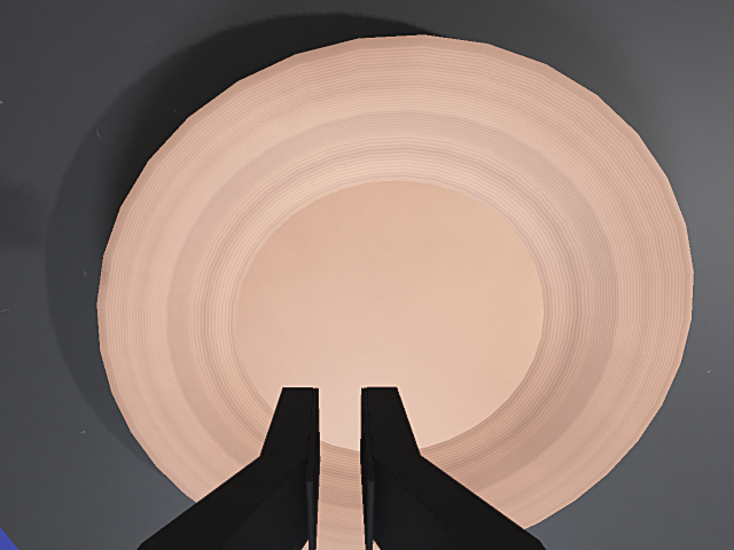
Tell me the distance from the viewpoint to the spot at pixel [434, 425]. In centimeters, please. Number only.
24
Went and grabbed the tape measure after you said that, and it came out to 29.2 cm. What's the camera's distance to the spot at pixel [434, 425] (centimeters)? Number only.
29.2
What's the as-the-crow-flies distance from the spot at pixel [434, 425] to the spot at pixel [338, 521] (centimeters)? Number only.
8.1
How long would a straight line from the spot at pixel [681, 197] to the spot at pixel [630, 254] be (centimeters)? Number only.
4.4
